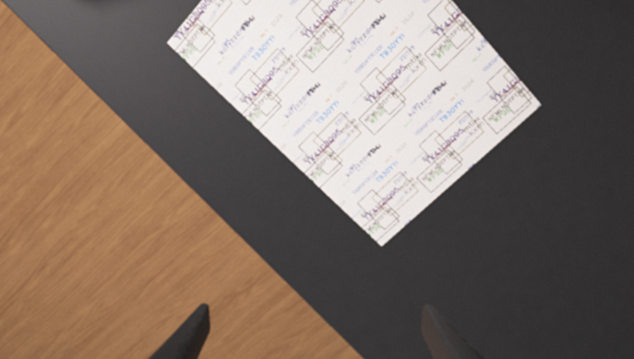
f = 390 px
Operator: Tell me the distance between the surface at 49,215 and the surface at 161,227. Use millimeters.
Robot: 344
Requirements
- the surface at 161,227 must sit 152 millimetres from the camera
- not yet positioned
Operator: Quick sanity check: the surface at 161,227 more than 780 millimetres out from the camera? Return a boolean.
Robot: True
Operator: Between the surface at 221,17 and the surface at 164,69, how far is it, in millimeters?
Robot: 74
